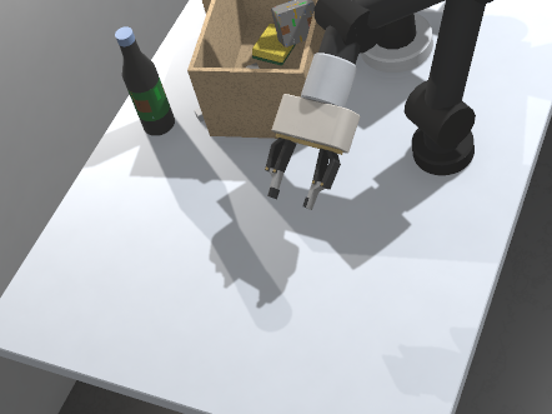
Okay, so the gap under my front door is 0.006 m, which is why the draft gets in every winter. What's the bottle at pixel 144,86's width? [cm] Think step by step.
Distance ≈ 190.6 cm
Opposite edges: (126, 87), (157, 75)
Span in the image = √((157 − 126)² + (87 − 75)²) = 33 px
Focal length ≈ 1100 px
Actual span = distance × span in the image ÷ focal length = 190.6 × 33 ÷ 1100 = 5.7 cm
